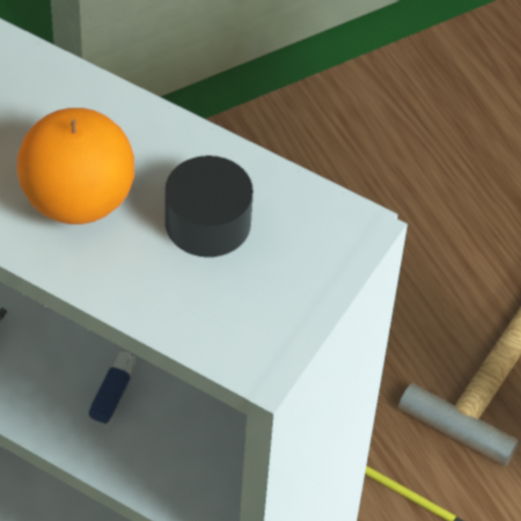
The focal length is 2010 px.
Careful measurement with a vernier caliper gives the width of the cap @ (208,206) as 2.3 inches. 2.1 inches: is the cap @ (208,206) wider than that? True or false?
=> True.
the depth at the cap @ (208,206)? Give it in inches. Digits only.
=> 53.1
